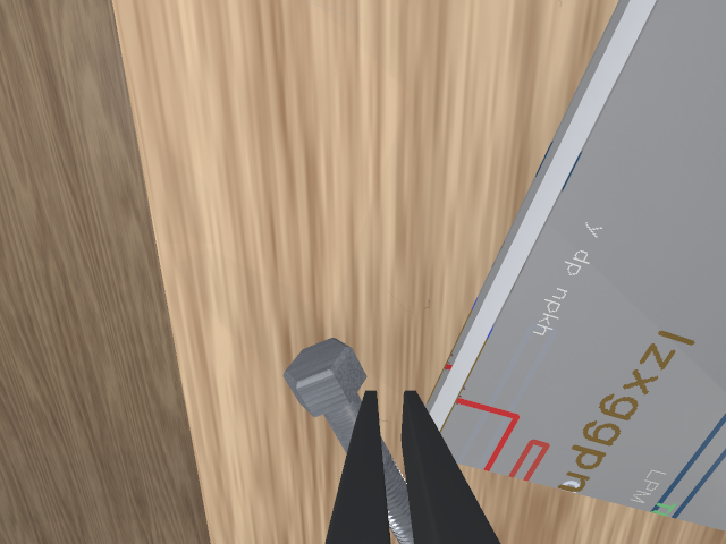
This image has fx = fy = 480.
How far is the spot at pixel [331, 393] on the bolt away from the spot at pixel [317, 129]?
6.9 centimetres
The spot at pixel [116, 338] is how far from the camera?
117.6 centimetres
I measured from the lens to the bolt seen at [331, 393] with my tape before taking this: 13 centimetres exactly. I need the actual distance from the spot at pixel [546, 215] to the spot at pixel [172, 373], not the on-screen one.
126.9 centimetres
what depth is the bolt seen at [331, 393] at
13 centimetres
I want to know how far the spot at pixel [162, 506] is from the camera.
141 centimetres
